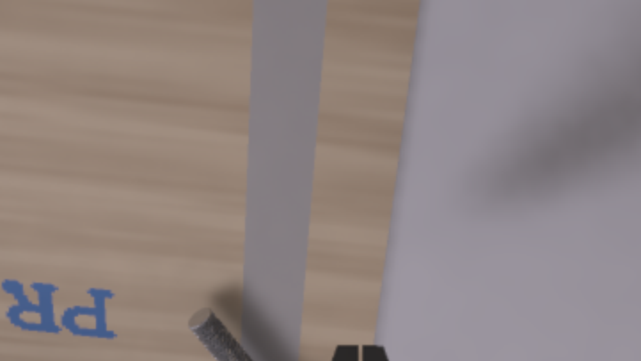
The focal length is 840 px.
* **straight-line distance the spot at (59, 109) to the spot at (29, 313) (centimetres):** 5
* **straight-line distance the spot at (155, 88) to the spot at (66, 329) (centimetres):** 6
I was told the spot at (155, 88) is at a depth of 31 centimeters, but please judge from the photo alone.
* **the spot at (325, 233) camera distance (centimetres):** 17
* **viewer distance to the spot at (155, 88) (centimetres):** 16
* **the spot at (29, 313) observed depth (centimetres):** 19
